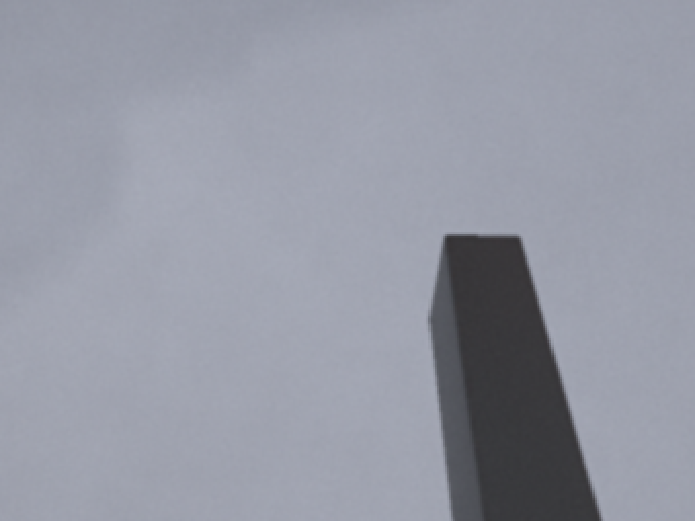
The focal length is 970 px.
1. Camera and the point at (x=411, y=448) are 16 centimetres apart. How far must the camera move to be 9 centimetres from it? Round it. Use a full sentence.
That would be 7 centimetres.
